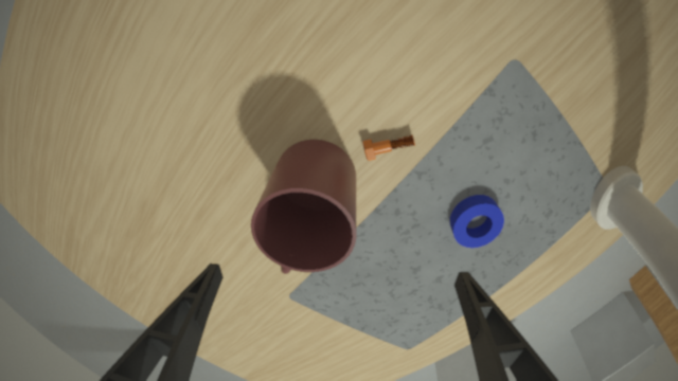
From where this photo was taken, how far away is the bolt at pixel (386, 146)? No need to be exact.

29 centimetres

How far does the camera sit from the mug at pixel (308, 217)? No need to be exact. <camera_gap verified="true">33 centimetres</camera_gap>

33 centimetres

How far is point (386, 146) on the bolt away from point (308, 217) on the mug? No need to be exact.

11 centimetres

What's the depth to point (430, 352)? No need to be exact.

50 centimetres

